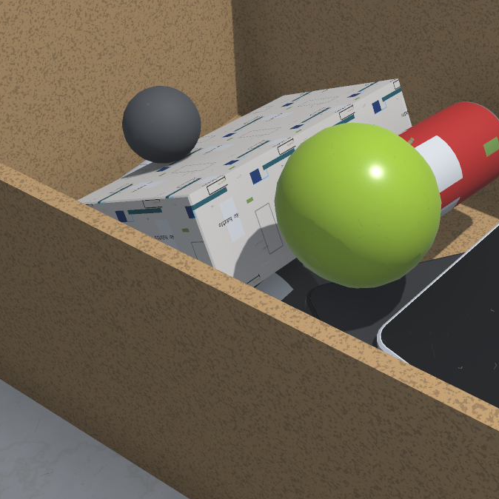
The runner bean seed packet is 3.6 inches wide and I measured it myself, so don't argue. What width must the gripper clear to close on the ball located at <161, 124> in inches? About 1.6 inches.
